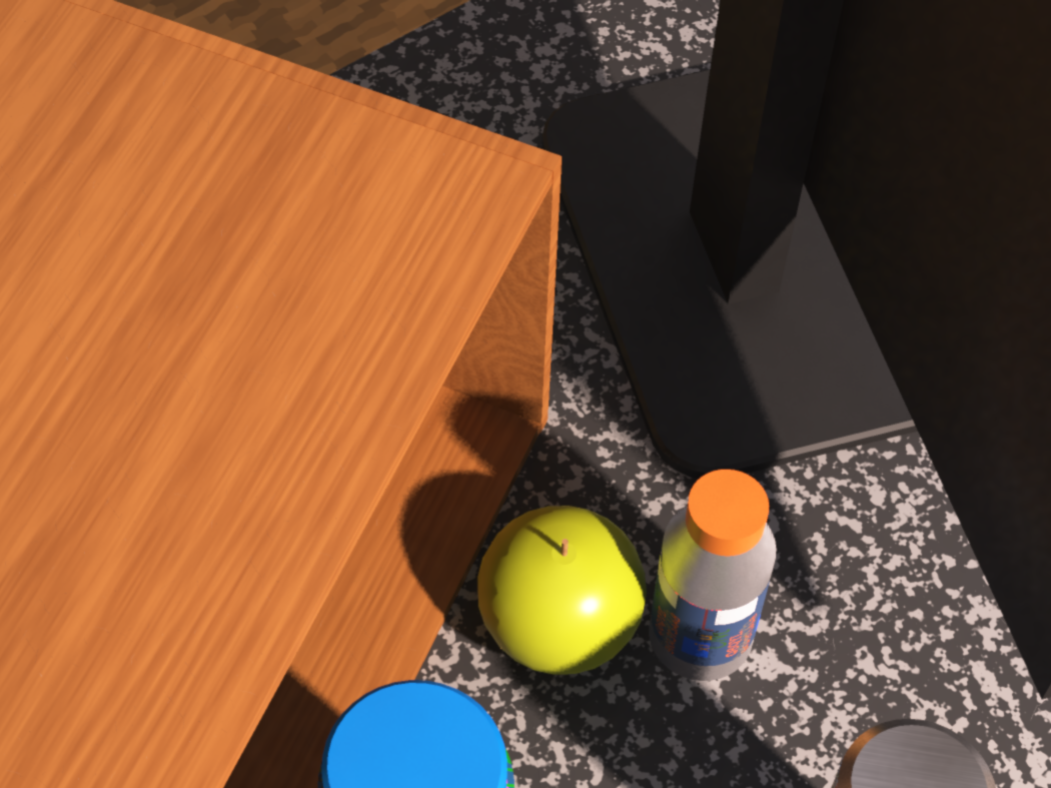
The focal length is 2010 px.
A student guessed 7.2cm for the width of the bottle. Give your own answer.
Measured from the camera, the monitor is 73.4cm away.
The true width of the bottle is 4.2cm.
